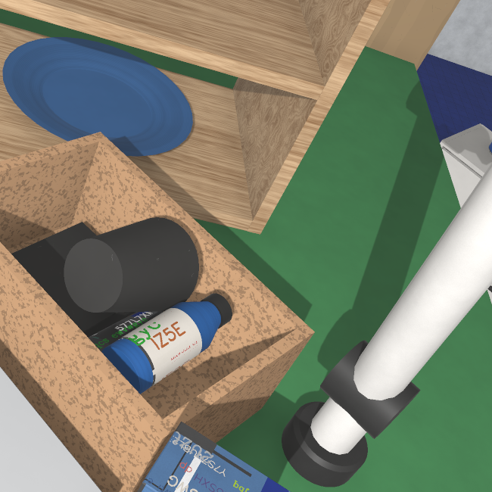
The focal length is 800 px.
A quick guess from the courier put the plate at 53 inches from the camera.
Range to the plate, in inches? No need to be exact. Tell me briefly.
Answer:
Depth: 41 inches.
